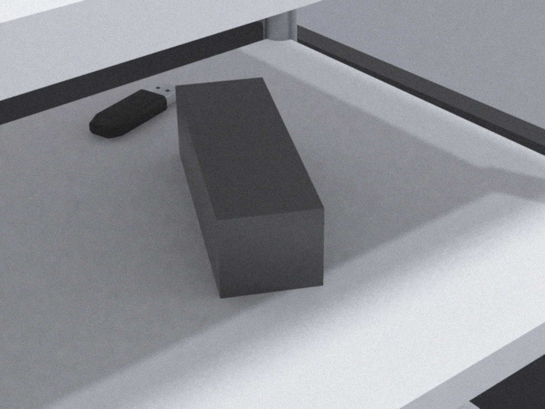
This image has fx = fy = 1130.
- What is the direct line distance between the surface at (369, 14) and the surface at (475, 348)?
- 99.3 in.
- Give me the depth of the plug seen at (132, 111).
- 18.4 in.
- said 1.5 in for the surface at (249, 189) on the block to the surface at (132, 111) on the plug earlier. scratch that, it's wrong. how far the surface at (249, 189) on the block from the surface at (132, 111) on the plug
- 4.6 in.
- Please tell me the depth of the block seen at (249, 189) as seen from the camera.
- 14.4 in.
